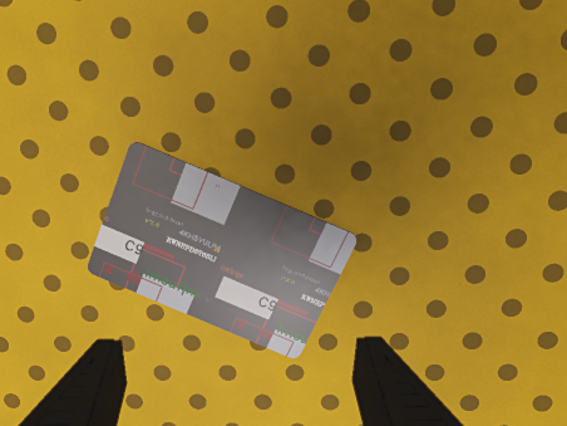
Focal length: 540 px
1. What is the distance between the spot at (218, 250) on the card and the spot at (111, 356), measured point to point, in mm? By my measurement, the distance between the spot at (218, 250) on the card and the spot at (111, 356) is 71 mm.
71 mm.
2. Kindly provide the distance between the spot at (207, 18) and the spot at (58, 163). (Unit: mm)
About 69 mm.
